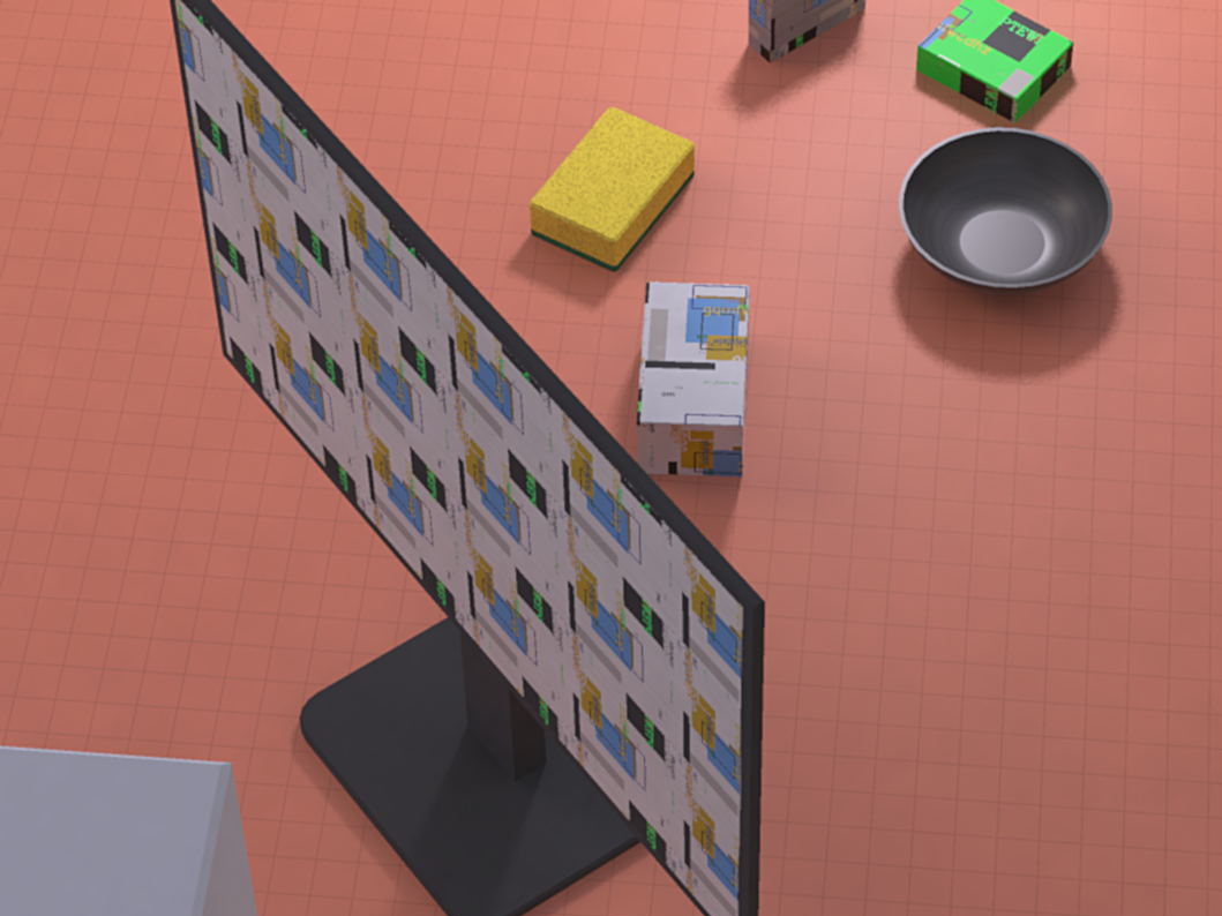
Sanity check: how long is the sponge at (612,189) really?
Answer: Along its longest axis, the sponge at (612,189) measures 0.12 m.
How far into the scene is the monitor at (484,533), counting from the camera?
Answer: The camera sees the monitor at (484,533) at a depth of 2.35 m.
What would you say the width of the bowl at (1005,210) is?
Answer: In reality, the bowl at (1005,210) is 0.15 m wide.
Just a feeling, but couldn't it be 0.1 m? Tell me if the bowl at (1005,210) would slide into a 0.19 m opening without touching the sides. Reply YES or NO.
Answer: YES
